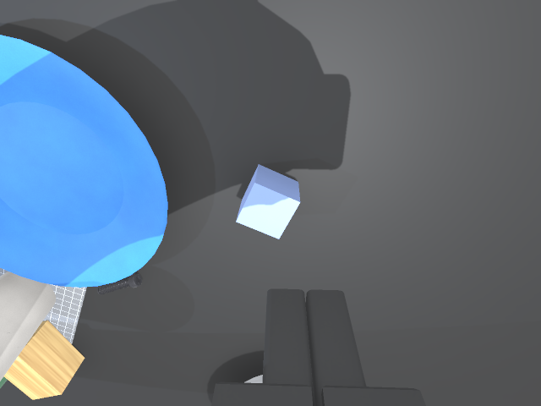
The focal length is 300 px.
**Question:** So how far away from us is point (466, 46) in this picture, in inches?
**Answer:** 7.3 inches

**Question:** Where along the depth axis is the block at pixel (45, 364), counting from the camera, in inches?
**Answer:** 12.1 inches

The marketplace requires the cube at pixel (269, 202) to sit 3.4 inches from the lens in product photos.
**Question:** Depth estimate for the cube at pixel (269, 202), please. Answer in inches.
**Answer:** 8.1 inches

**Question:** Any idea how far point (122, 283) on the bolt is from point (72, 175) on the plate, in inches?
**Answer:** 4.3 inches

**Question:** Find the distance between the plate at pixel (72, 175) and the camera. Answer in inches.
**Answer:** 9.2 inches

